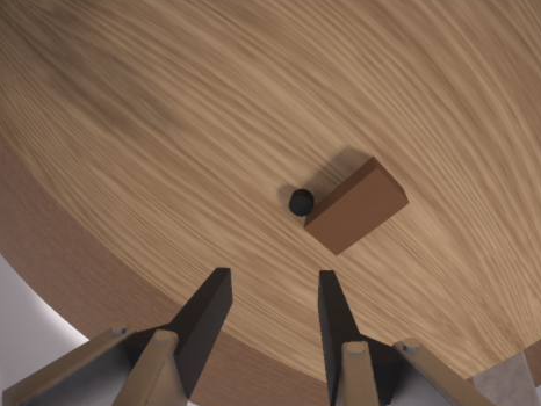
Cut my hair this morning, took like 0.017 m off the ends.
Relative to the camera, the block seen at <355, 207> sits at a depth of 0.21 m.
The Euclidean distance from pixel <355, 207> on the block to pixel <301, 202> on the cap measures 0.05 m.
